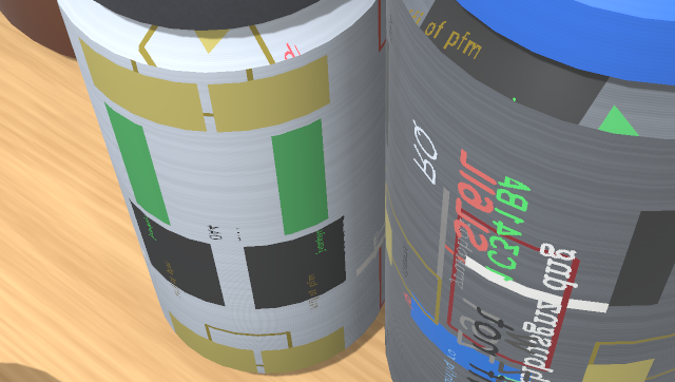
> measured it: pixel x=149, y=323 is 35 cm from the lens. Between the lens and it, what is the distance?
35 cm
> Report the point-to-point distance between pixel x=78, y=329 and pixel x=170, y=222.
9.6 cm
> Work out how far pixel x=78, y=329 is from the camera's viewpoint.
35 cm
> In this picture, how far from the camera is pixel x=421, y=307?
26.4 cm
